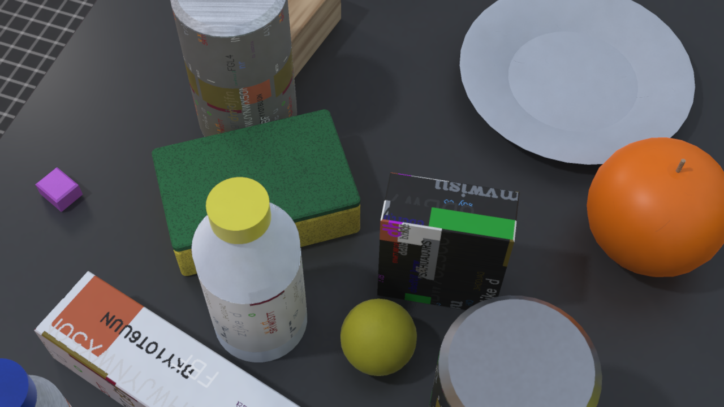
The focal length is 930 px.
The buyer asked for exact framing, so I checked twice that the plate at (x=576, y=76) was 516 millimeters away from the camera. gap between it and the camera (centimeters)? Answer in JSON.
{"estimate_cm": 51.6}
